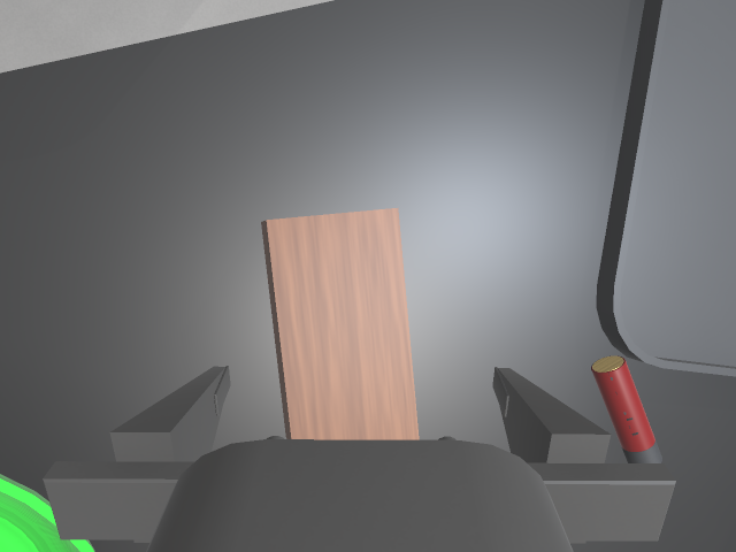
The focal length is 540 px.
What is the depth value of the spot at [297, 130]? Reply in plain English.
Depth: 19.8 centimetres.
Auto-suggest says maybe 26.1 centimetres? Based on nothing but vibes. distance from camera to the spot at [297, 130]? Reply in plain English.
I'd estimate 19.8 centimetres.
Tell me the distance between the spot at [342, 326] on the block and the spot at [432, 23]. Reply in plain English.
Roughly 12.2 centimetres.
